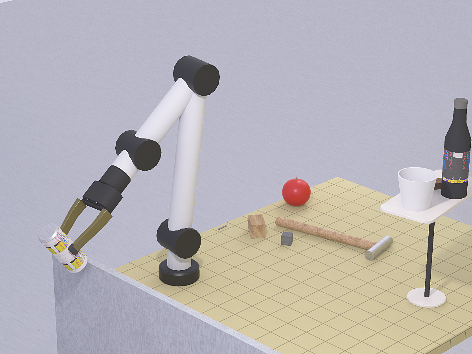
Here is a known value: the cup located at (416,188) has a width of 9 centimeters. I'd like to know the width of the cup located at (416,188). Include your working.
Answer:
Actual span = 9.0 cm, as given
So the width is 9.0 cm.
